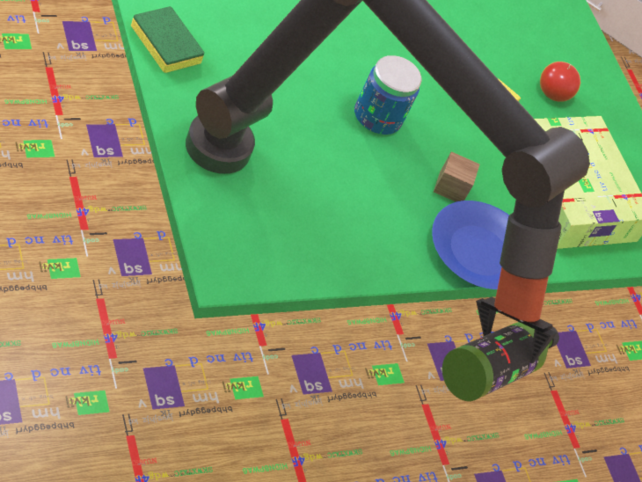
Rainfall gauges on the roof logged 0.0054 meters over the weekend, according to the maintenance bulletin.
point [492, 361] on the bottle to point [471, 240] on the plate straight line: 0.41 meters
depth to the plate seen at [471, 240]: 2.14 meters
